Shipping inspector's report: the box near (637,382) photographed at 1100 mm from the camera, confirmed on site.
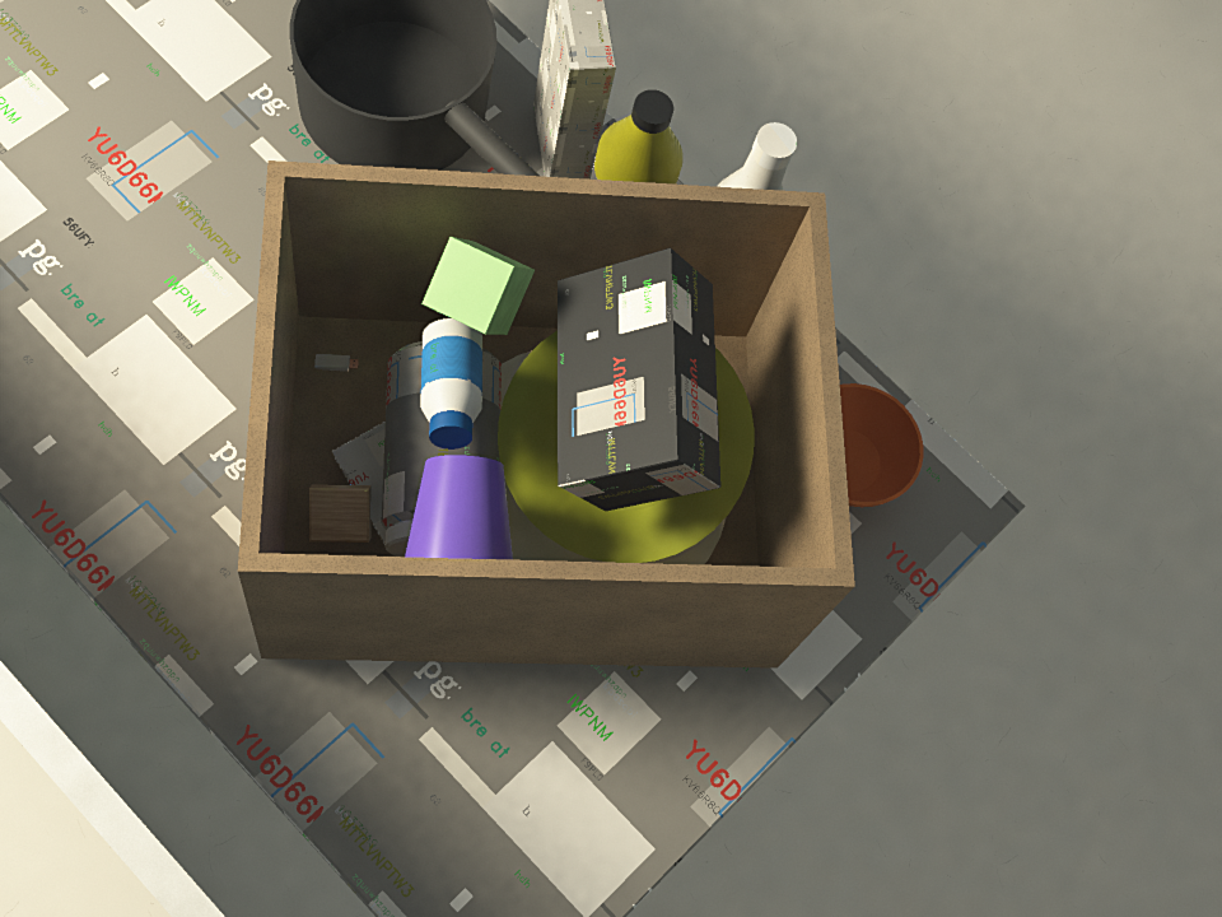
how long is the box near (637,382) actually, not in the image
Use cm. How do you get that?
Distance = 110.0 cm (given)
Edge pixels: (630, 260), (640, 503)
Size in the image = sqrt((640 - 630)**2 + (503 - 260)**2) = 243 px
Focal length ~ 1580 px
Real size = distance * size in the image / focal length = 110.0 * 243 / 1580 = 16.9 cm
